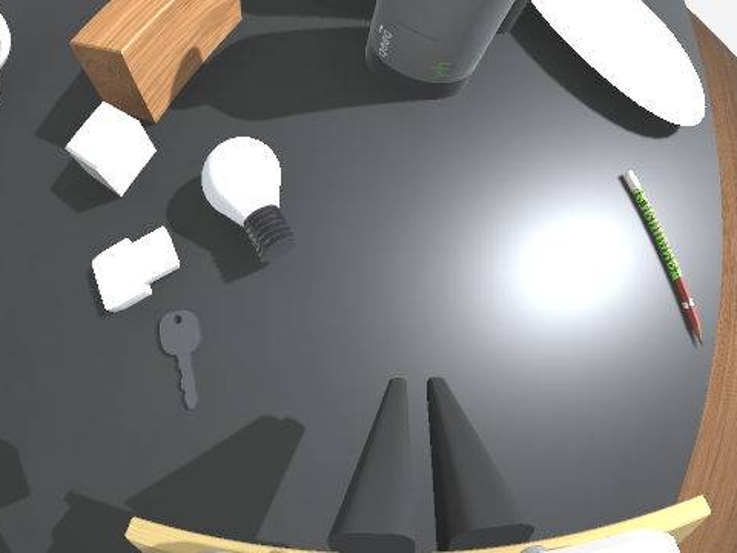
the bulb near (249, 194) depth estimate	14.1 centimetres
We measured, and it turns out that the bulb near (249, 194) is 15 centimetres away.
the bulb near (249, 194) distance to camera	15 centimetres
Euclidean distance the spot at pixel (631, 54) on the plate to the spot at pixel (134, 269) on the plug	43.5 centimetres
